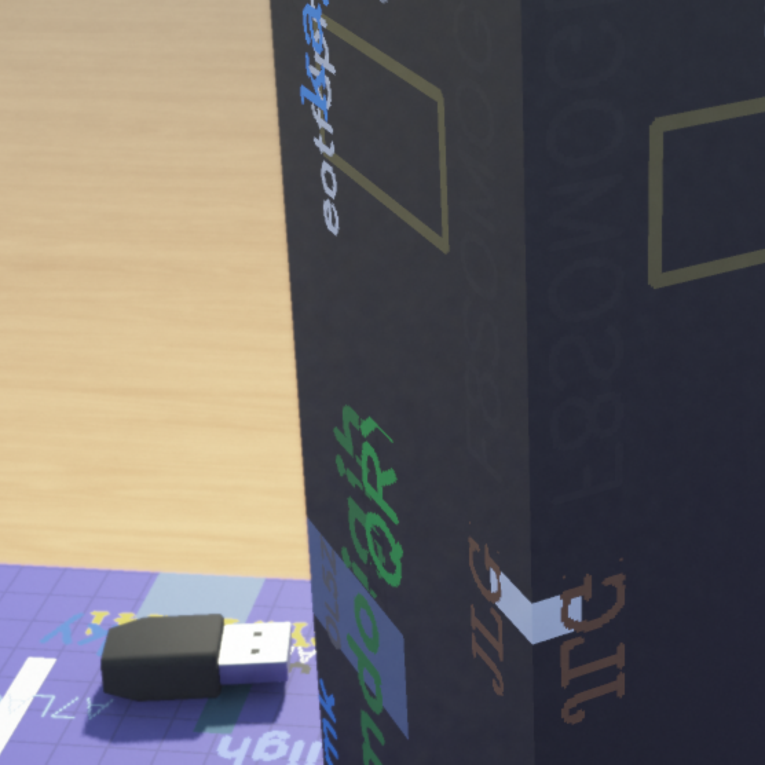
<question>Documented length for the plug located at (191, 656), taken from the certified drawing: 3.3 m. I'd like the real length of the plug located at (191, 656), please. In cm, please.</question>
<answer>Roughly 3.3 centimetres. The 3.3 m figure must have the wrong number or unit.</answer>
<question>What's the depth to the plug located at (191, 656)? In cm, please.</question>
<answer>33.2 centimetres.</answer>
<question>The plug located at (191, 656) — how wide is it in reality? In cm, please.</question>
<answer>1.5 centimetres.</answer>
